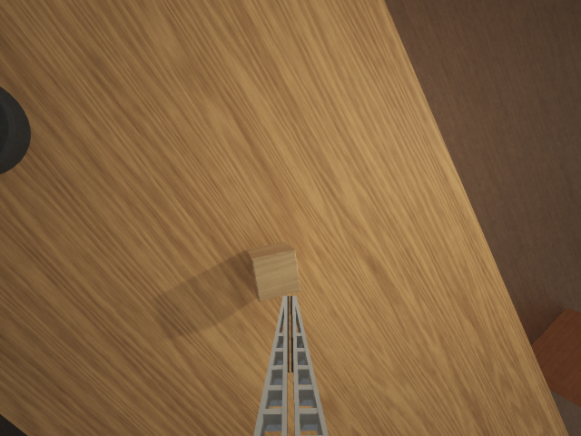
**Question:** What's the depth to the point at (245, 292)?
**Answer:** The range from the camera to the point at (245, 292) is 29.3 cm.

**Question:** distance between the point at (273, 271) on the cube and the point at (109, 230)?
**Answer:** The Euclidean distance from the point at (273, 271) on the cube to the point at (109, 230) measures 17.1 cm.

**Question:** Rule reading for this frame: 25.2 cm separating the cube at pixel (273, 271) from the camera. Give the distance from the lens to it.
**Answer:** The camera sees the cube at pixel (273, 271) at a depth of 25.2 cm.

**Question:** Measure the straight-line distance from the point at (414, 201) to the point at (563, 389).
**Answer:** Taking depth into account, the point at (414, 201) and the point at (563, 389) are 196.2 cm apart.

